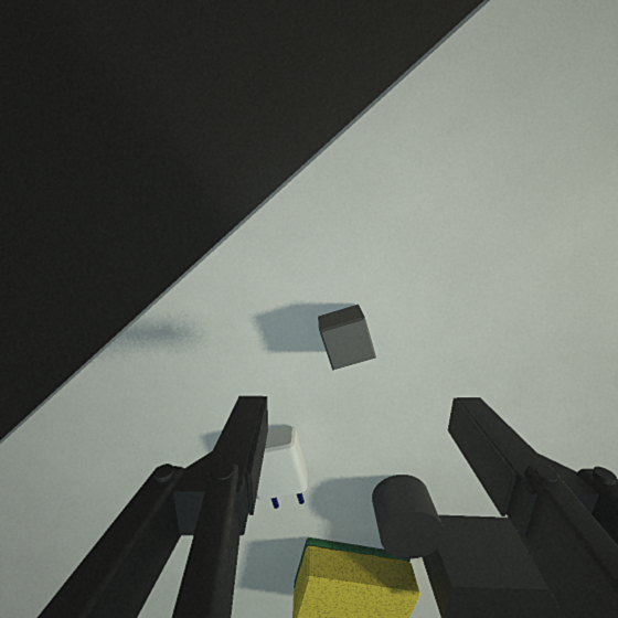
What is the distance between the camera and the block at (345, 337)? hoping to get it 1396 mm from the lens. 174 mm
